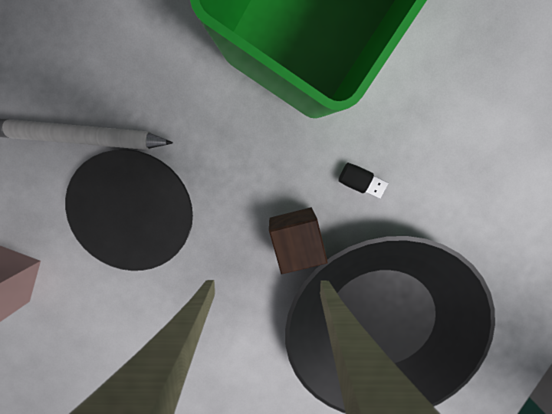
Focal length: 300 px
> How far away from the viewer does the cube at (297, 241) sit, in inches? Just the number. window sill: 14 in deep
7.5
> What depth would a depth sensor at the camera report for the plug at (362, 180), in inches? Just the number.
8
